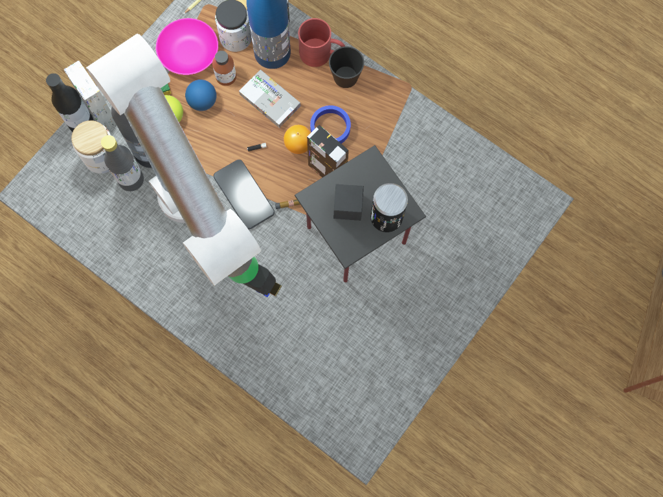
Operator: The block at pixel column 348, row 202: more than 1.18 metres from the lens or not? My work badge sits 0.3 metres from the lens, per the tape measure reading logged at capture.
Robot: Yes.
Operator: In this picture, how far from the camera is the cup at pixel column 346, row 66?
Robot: 2.2 metres.
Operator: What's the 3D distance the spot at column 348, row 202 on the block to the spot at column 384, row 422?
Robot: 0.5 metres.
